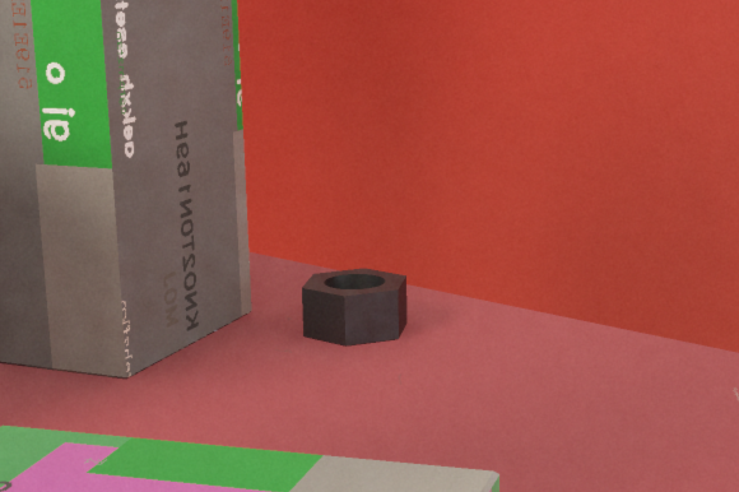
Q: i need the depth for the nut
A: The camera is 14.8 in from the nut.
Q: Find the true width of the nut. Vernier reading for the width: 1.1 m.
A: 1.1 m can't be right. It looks like about 1.1 in.
